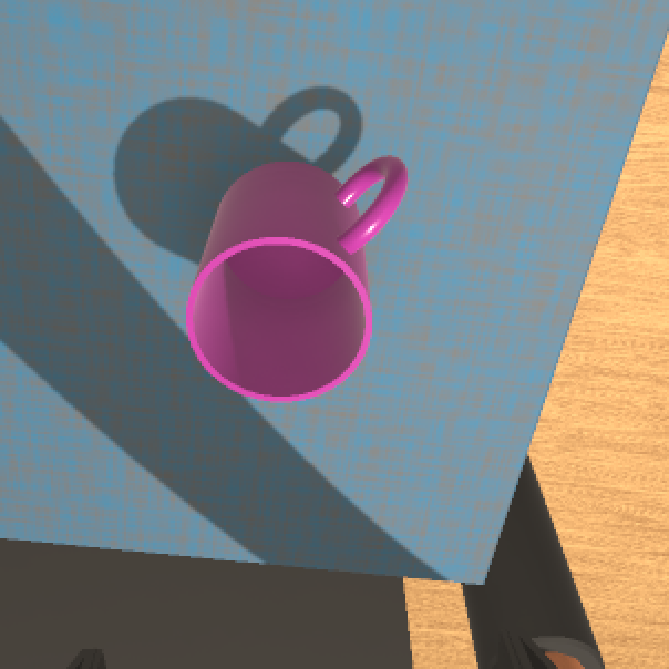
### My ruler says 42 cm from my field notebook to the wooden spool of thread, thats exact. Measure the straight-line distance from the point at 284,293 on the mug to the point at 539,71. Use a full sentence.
In the real scene, the point at 284,293 on the mug and the point at 539,71 are separated by 16.8 cm, point to point.

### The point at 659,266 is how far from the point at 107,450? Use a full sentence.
Measured point to point, the point at 107,450 and the point at 659,266 are 92.5 cm apart.

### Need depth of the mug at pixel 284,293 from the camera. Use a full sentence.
The camera is separated from the mug at pixel 284,293 by 42.7 cm.

